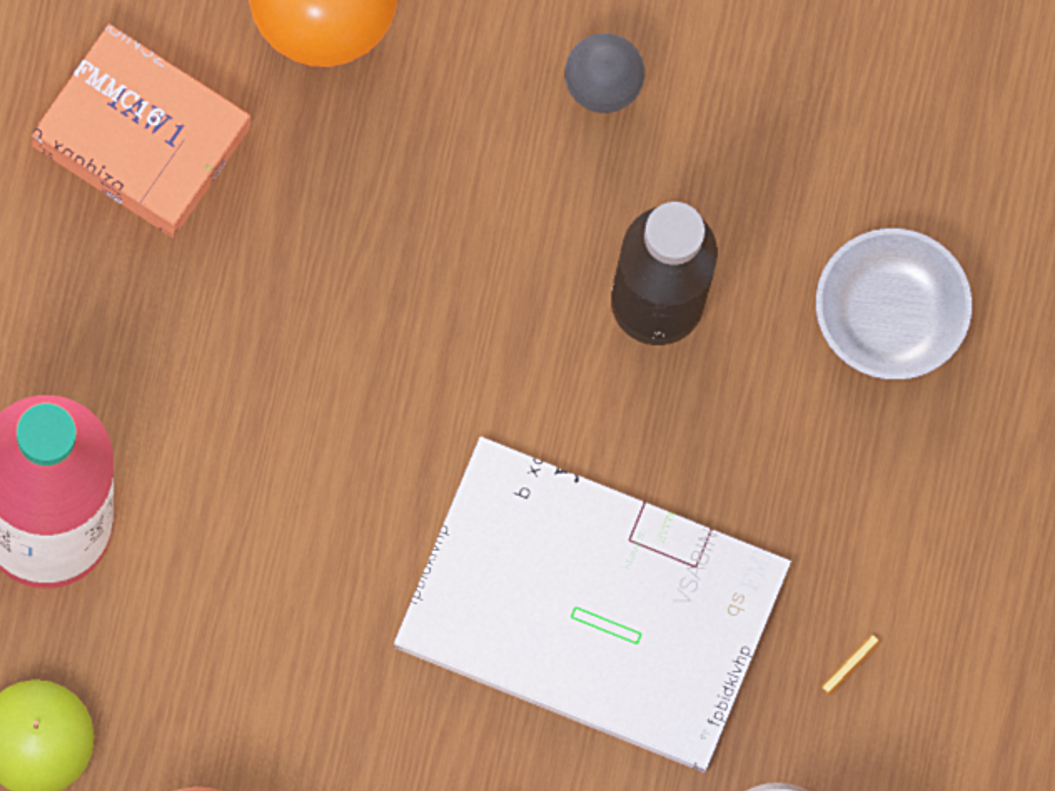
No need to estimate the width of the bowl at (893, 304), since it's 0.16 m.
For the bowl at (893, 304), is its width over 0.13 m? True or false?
true
